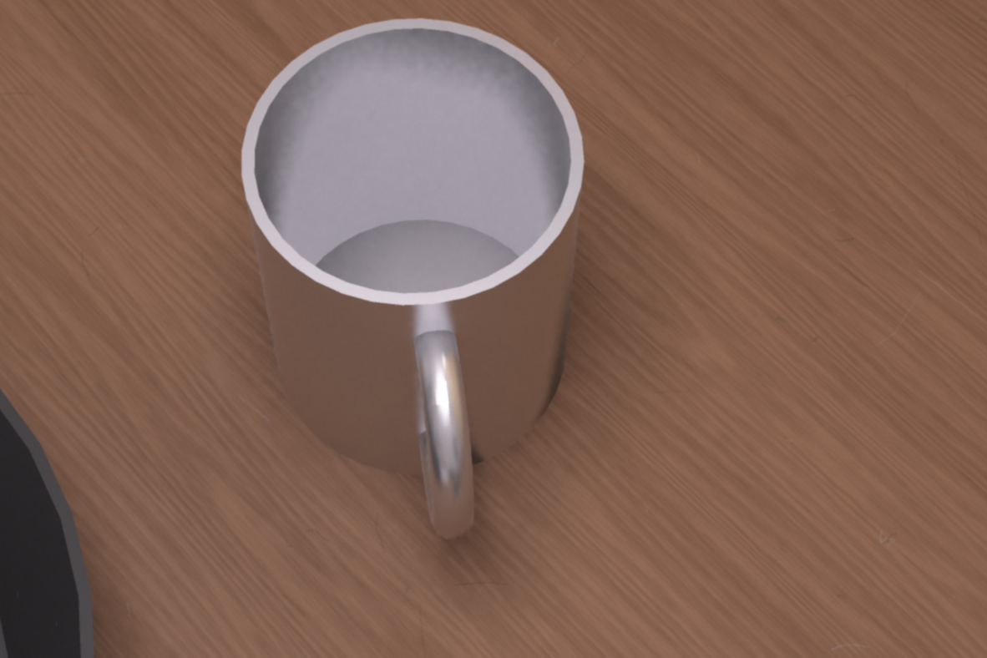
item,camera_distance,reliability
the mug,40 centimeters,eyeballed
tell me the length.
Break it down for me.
Depth ≈ 49.3 cm
Edges: (383, 470), (426, 19)
Span in the image = √((426 - 383)² + (470 - 19)²) = 453 px
Focal length ≈ 1940 px
True span = depth × span in the image / focal length = 49.3 × 453 / 1940 = 11.5 cm
